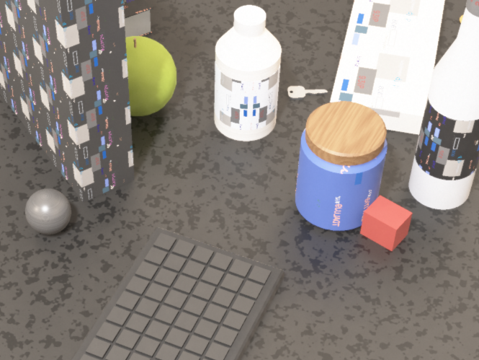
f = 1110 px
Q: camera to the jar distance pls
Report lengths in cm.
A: Around 99 cm.
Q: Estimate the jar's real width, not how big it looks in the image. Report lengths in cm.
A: Around 7.6 cm.
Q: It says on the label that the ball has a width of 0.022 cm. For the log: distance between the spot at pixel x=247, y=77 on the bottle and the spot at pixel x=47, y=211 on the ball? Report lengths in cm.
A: Around 23.3 cm.
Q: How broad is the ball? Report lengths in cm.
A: That 0.022 cm doesn't fit this picture. I'd estimate 4.2 cm.
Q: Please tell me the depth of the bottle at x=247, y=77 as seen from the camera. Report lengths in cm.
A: Around 106.8 cm.
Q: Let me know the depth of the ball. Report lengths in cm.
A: Around 102.1 cm.
